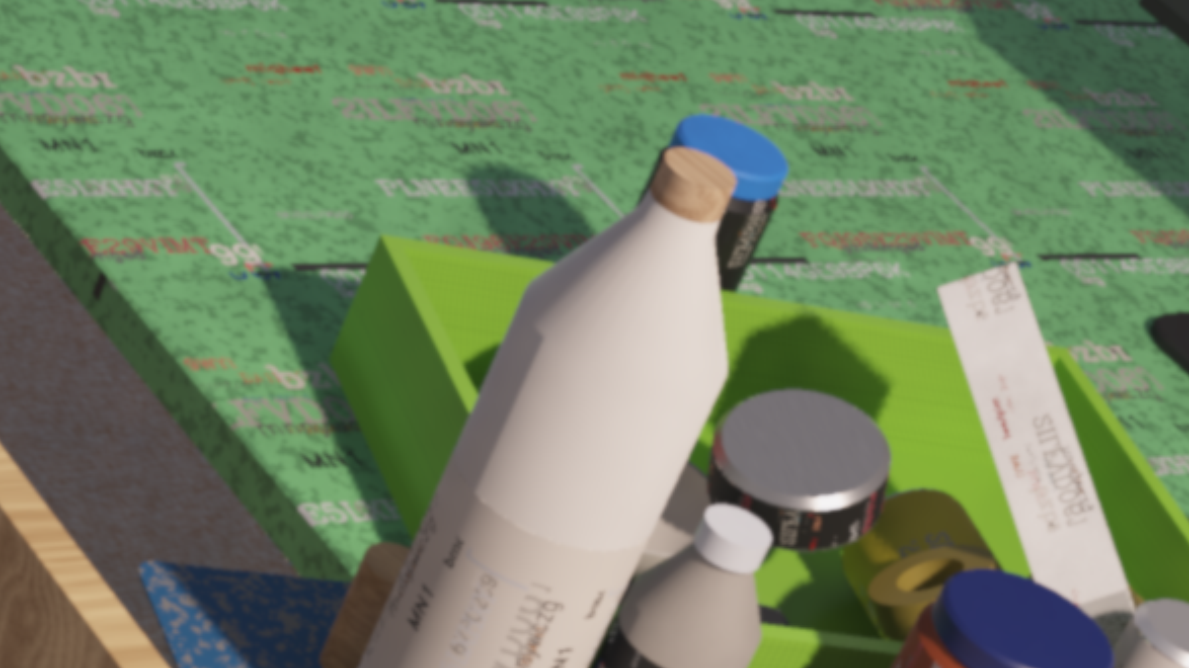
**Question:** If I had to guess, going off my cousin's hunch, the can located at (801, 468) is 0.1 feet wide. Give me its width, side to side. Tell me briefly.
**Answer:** My estimate is 0.3 feet.

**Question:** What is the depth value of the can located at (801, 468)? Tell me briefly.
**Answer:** 6.4 feet, roughly.

